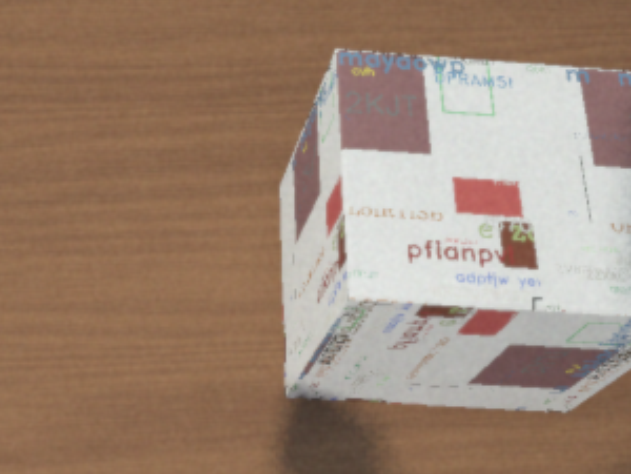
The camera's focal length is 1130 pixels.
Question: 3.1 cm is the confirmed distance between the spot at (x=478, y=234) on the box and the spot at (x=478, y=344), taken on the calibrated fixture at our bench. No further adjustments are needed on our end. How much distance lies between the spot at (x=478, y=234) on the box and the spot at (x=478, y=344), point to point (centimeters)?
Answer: 3.1 cm

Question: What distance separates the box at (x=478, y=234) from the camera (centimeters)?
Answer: 27.1 cm

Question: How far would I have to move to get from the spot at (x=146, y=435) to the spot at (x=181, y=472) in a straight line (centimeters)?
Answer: 1.4 cm

